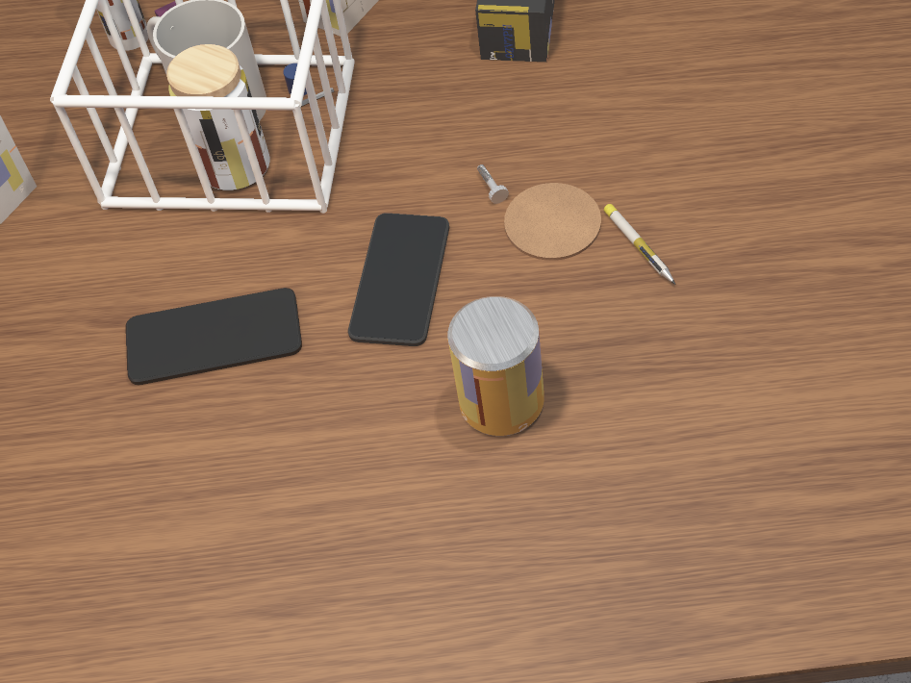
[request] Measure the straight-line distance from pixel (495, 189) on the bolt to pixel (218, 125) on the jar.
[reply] 0.26 meters
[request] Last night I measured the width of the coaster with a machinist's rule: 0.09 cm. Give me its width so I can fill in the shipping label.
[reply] Roughly 0.09 meters. The 0.09 cm figure must have the wrong number or unit.
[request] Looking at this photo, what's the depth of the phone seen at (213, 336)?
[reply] 1.24 meters
